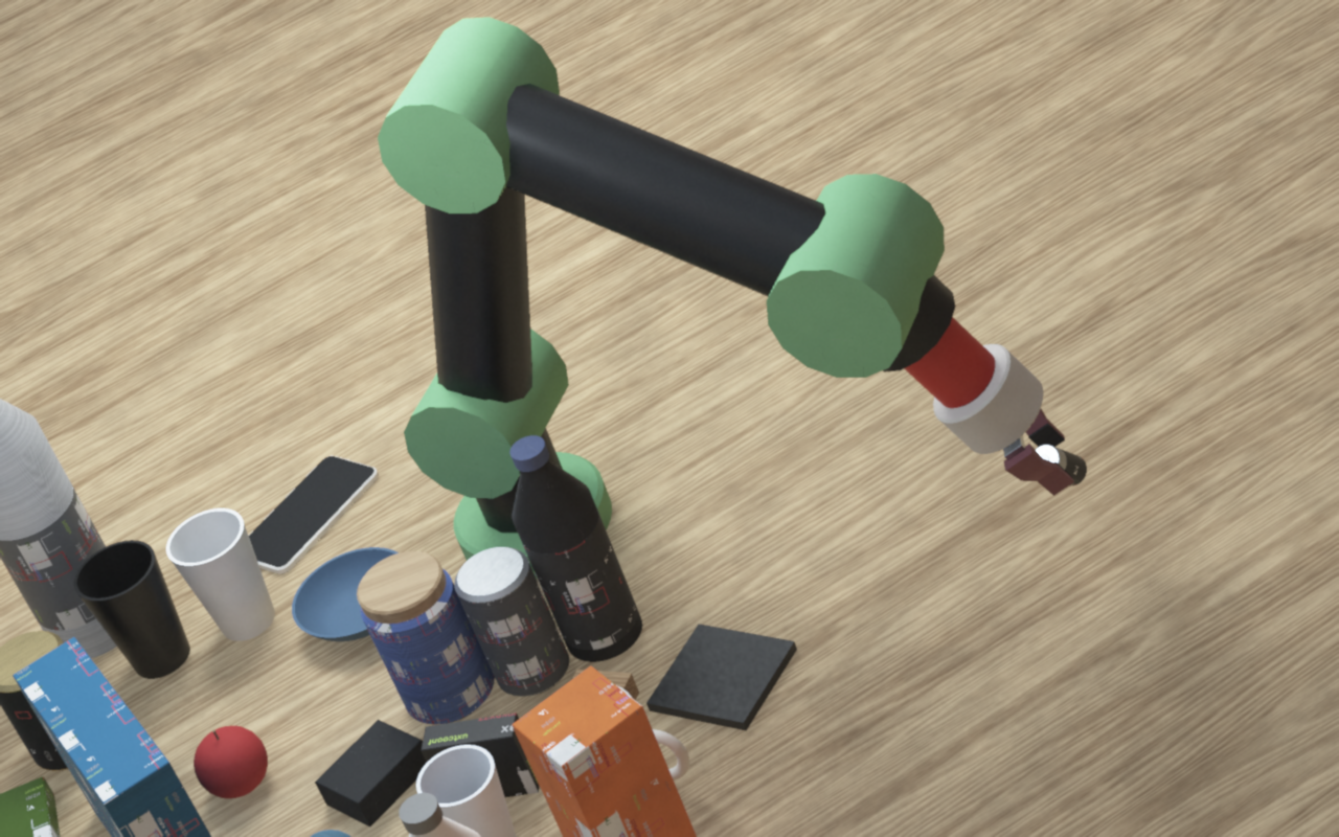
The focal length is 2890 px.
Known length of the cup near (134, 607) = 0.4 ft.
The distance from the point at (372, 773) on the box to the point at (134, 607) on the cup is 1 ft.
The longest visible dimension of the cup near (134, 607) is 0.4 ft.
